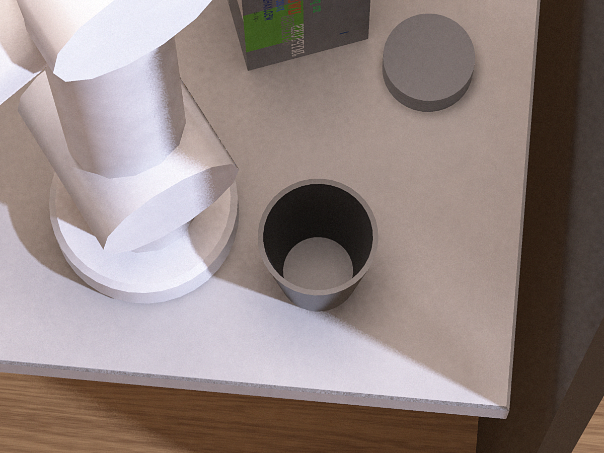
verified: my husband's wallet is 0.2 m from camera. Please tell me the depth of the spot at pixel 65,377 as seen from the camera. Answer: Approximately 1.51 m
